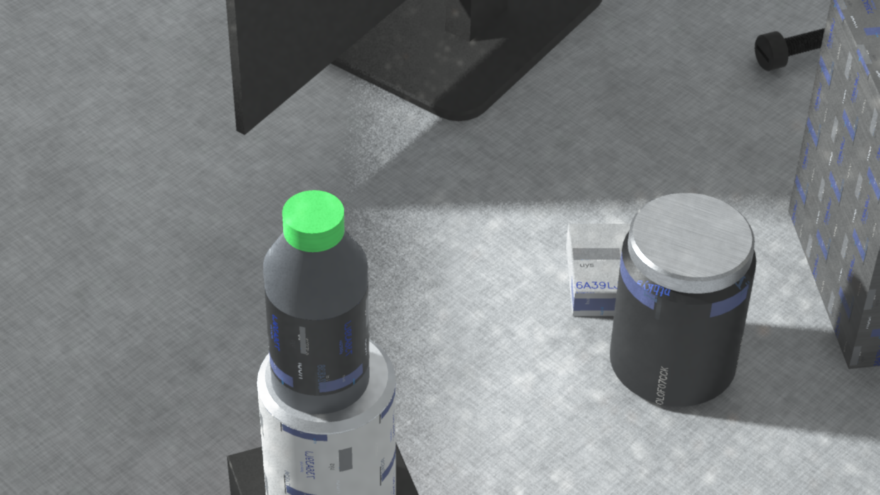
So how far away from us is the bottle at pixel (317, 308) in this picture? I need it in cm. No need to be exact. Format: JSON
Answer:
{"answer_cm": 95}
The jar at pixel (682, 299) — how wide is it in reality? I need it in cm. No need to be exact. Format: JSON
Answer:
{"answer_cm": 9}
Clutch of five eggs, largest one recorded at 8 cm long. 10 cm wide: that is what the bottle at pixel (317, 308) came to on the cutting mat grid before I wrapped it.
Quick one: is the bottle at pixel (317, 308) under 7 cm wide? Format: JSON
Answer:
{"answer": false}
